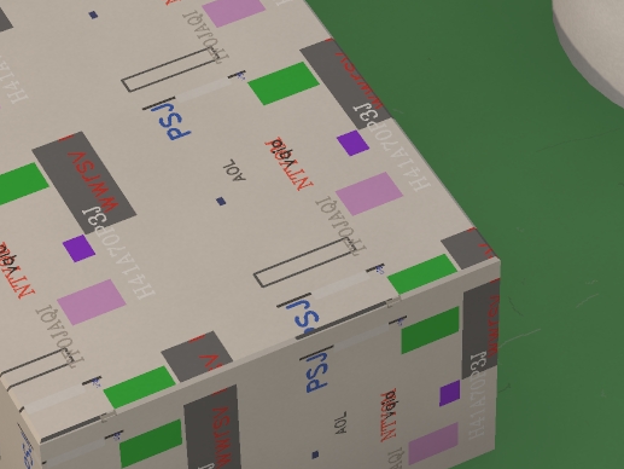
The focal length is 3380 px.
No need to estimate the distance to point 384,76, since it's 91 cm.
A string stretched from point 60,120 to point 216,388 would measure 9 cm.
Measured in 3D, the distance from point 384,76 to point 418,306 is 15 cm.
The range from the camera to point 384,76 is 91 cm.
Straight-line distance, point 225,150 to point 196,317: 5 cm.
